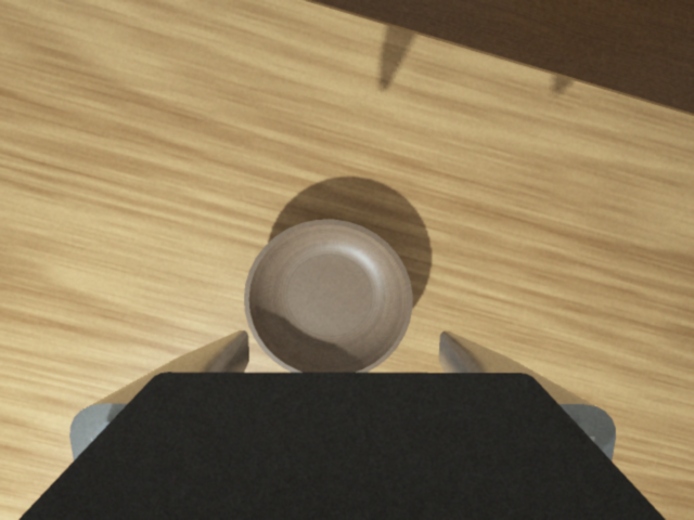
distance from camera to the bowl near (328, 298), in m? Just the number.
0.243
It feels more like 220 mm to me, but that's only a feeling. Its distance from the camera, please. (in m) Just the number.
0.243
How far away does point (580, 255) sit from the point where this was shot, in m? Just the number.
0.241
